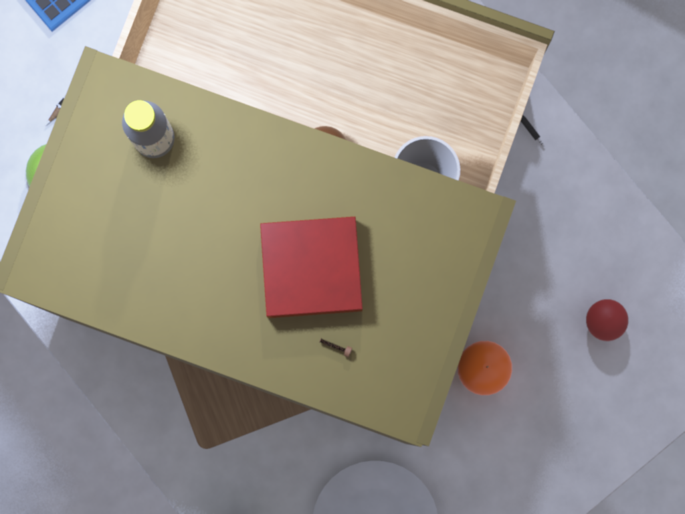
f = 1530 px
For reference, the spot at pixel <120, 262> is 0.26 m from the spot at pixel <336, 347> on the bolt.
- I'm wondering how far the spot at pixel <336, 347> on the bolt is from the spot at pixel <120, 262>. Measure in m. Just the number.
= 0.26
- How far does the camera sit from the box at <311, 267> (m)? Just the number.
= 1.68
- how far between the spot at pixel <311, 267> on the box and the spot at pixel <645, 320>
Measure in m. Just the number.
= 0.64
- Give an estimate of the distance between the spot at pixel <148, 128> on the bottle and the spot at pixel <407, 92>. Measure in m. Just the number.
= 0.39
